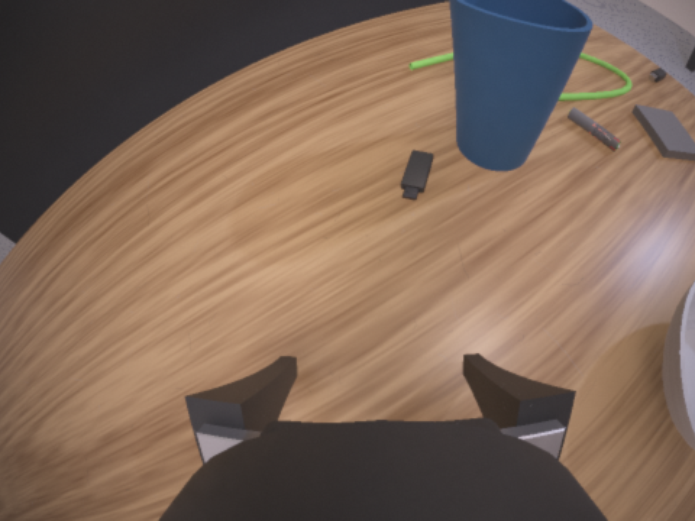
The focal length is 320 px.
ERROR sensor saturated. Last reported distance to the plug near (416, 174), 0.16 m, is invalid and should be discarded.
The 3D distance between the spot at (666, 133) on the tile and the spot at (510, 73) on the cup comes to 0.2 m.
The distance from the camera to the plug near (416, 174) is 0.17 m.
